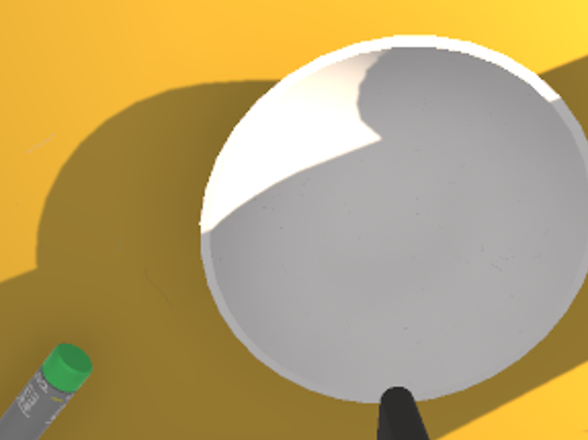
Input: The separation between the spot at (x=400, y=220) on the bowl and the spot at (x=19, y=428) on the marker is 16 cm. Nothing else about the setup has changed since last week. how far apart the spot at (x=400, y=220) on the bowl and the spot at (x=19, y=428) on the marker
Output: 16 cm
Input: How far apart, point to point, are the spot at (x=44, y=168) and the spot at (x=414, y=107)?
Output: ~12.7 cm
